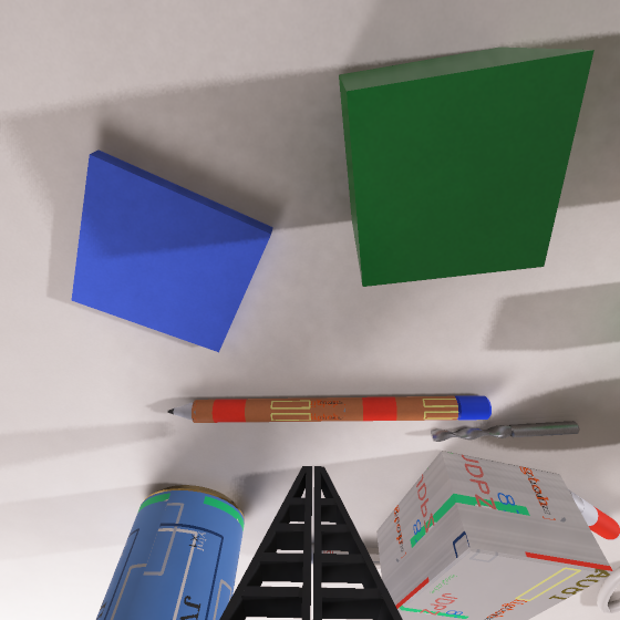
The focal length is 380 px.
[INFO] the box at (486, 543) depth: 13.5 centimeters
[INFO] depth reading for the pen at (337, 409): 14 centimeters
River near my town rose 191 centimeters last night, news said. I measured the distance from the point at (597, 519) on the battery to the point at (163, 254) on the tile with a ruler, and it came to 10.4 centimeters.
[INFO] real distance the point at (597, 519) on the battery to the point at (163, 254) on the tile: 10.4 centimeters
